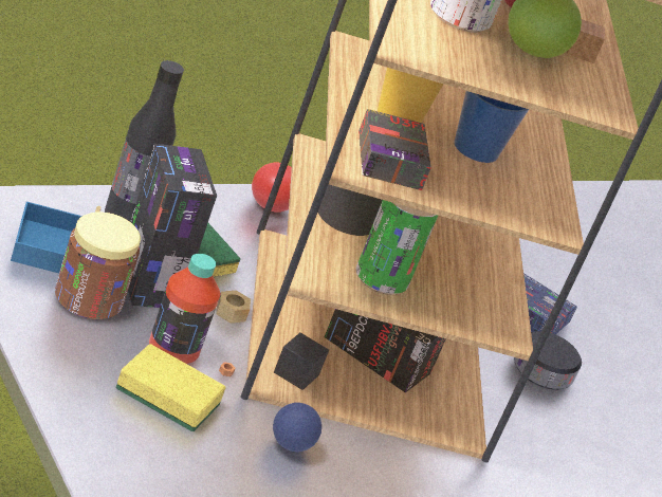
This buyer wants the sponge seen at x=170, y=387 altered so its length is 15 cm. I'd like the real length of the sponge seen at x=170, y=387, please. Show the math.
Distance ≈ 208.7 cm
Edge pixels: (128, 363), (212, 411)
Size in pixels = sqrt((212 - 128)^2 + (411 - 363)^2) = 97 px
Focal length ≈ 1820 px
True size = distance * size in pixels / focal length = 208.7 * 97 / 1820 = 11.1 cm
